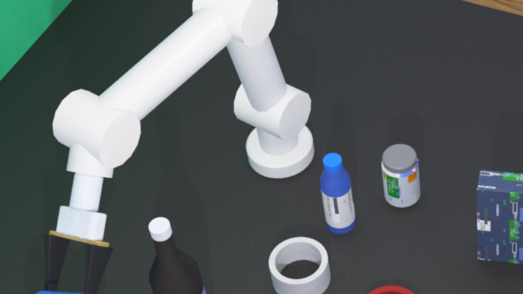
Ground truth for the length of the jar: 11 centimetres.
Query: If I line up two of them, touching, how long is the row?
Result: 22 centimetres
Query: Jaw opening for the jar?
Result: about 6 centimetres
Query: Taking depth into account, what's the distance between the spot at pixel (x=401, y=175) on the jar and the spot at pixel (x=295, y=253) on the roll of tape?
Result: about 22 centimetres
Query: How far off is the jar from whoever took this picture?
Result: about 220 centimetres
